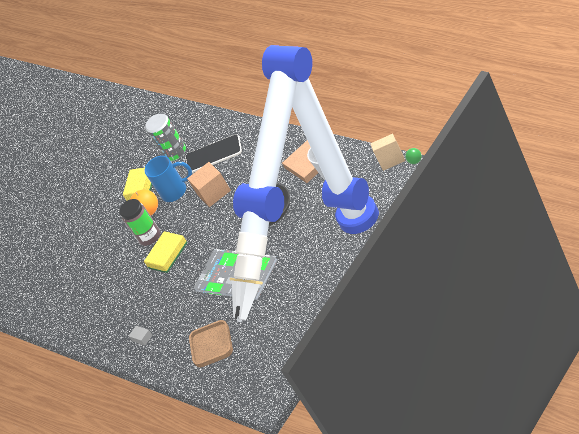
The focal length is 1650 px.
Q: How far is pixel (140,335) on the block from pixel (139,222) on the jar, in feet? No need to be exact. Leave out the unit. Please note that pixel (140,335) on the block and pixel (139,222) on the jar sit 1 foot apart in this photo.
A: 1
